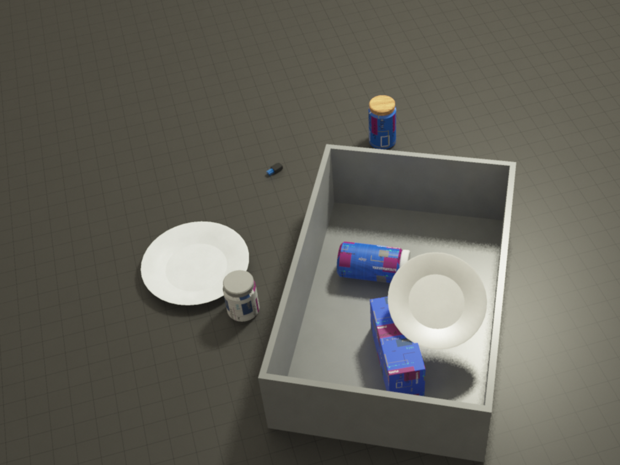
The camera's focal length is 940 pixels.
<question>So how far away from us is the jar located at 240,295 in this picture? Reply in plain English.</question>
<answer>The depth of the jar located at 240,295 is 1.86m.</answer>
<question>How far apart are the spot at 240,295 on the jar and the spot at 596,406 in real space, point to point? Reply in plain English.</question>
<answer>The direct distance between the spot at 240,295 on the jar and the spot at 596,406 works out to 0.71m.</answer>
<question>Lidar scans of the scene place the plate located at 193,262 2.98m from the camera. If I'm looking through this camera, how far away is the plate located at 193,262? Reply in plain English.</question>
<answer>The z-distance from the camera to the plate located at 193,262 is 2.98m.</answer>
